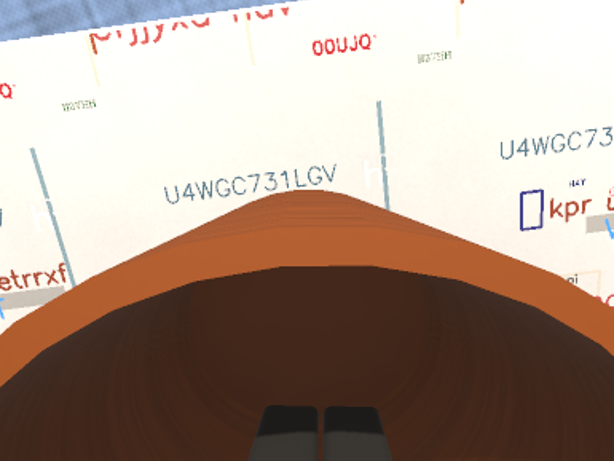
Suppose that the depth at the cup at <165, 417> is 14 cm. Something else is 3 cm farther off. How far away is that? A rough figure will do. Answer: Going by the figure you gave, it's 17 cm.
